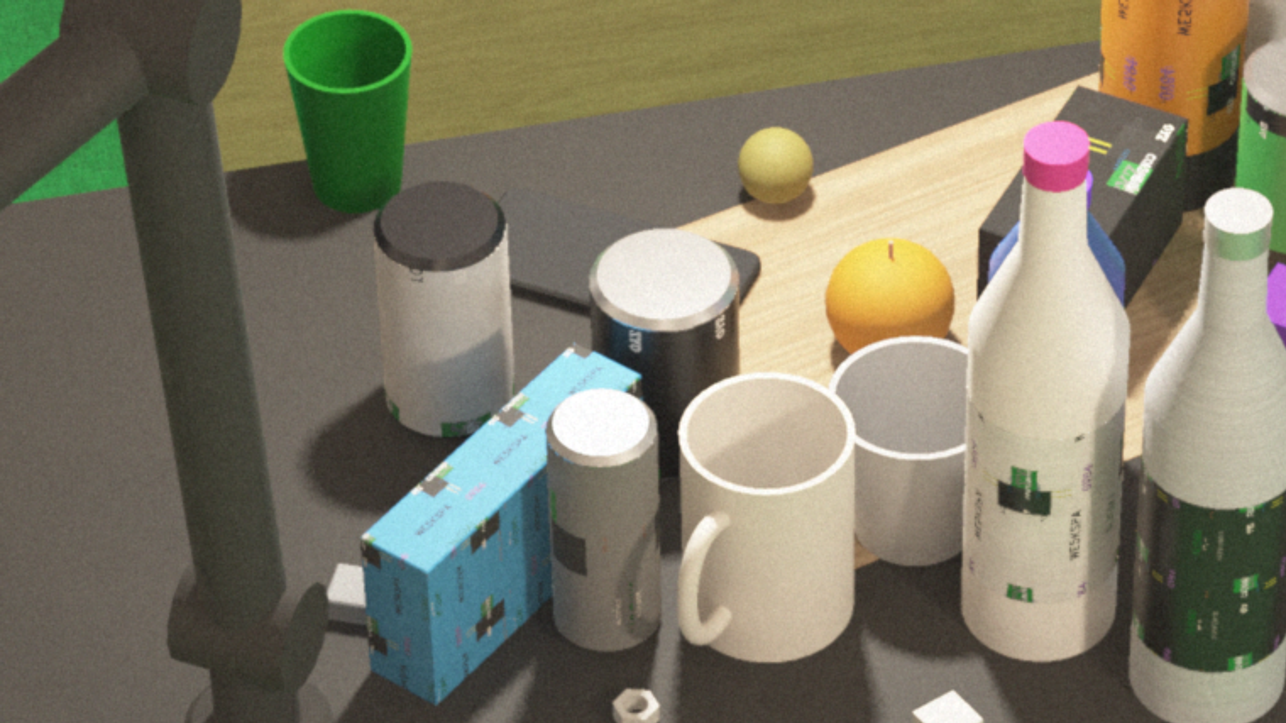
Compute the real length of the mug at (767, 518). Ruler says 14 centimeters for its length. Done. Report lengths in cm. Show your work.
Physical size = 14.0 cm (given)
So the length is 14.0 cm.
